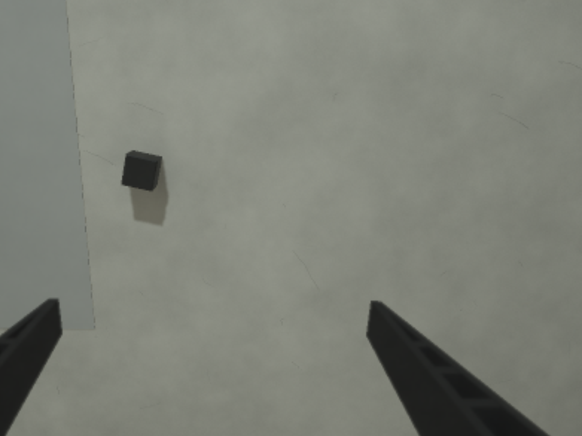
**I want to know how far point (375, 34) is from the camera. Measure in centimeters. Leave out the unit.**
29.4

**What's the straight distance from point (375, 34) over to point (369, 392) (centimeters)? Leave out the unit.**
29.7

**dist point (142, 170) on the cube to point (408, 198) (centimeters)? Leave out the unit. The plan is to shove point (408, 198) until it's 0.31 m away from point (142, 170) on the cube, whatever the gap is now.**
20.5

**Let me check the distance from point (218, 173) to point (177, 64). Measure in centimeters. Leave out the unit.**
8.5

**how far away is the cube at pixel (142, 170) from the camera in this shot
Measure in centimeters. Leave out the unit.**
27.1

